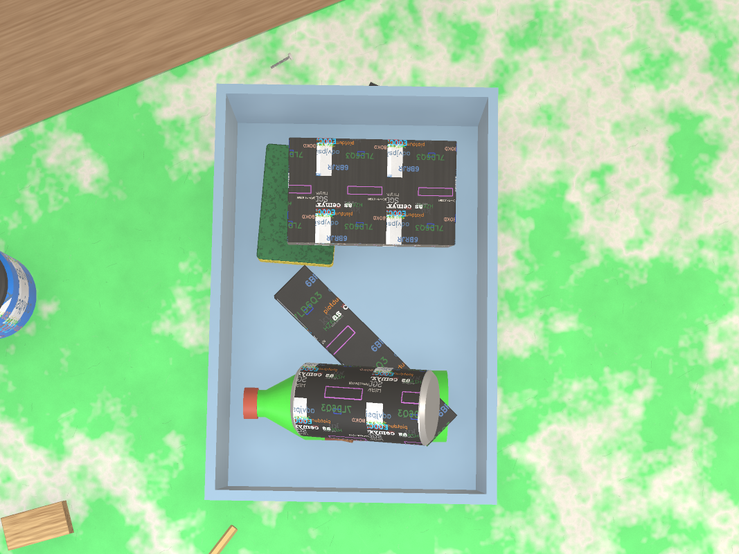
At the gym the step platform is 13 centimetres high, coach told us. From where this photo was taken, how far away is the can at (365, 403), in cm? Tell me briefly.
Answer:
118.3 centimetres or so.
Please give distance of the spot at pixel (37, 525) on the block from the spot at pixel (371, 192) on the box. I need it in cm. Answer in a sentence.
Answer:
My estimate is 45.2 centimetres.
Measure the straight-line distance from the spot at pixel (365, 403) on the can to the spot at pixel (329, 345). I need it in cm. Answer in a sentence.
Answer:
It comes to 7.6 centimetres.
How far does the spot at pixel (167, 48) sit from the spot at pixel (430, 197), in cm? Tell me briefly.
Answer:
About 102.6 centimetres apart.
